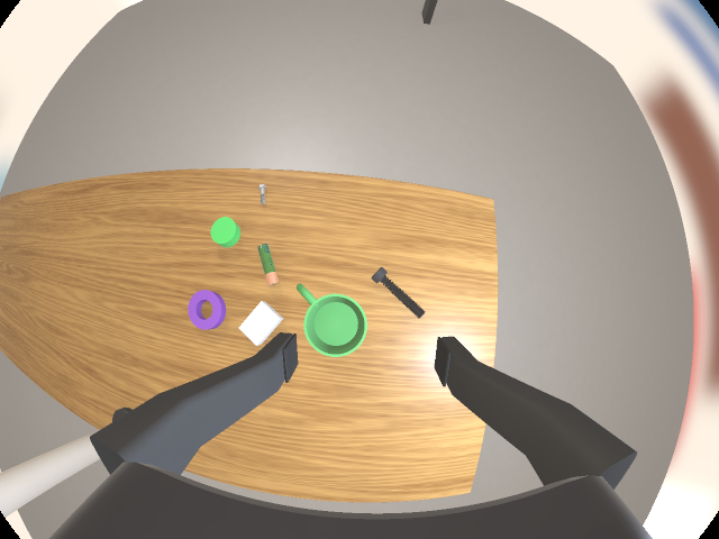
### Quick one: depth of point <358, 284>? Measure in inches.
16.5 inches.

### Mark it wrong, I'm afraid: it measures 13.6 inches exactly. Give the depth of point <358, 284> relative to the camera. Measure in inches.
13.6 inches.

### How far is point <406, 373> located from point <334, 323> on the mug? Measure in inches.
4.5 inches.

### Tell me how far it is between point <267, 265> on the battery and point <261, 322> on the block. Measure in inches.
2.8 inches.

